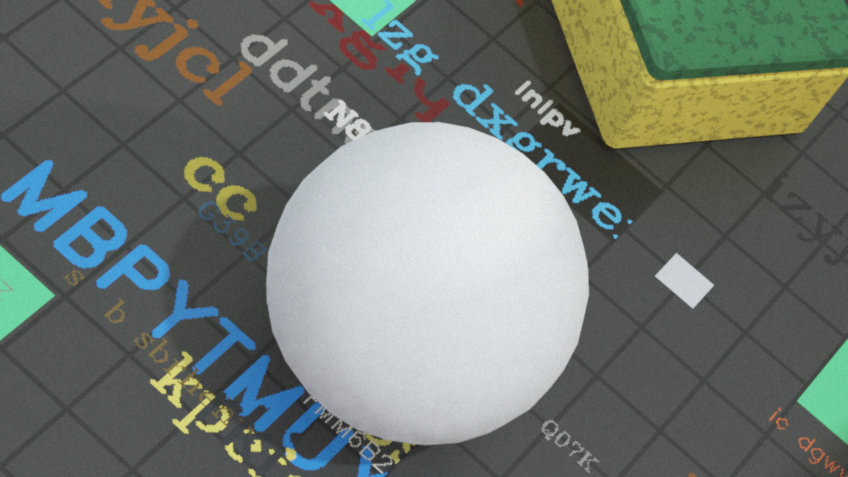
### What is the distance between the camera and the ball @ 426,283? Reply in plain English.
Estimated at 380 mm.

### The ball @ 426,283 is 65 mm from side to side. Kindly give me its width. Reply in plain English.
65 mm wide.

